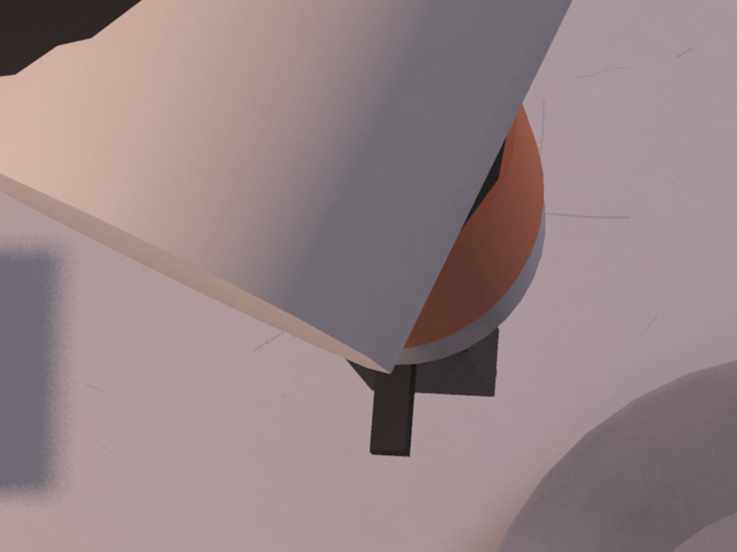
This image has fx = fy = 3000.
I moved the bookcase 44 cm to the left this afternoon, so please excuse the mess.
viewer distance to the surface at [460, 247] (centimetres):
60.9
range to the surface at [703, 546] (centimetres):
98.7
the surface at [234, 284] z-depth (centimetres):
49.9
